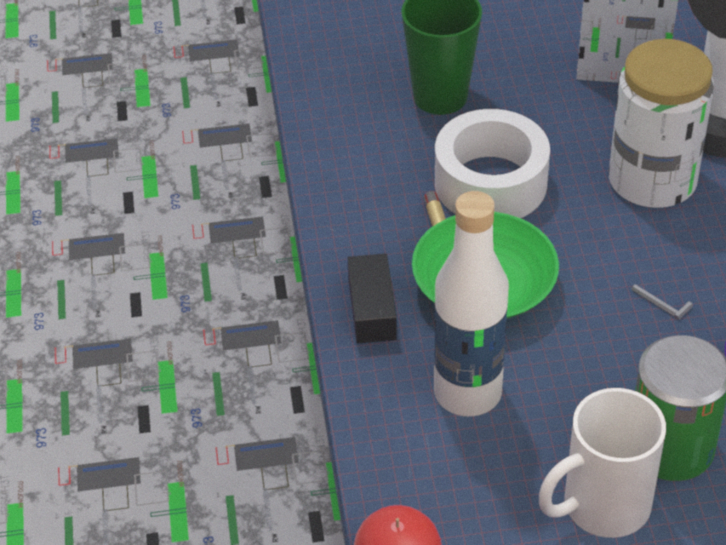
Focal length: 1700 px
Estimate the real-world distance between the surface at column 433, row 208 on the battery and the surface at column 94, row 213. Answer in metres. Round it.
1.1
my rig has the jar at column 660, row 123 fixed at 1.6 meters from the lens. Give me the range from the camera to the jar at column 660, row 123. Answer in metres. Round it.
1.6
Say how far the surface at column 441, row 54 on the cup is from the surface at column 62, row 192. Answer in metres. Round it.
1.1
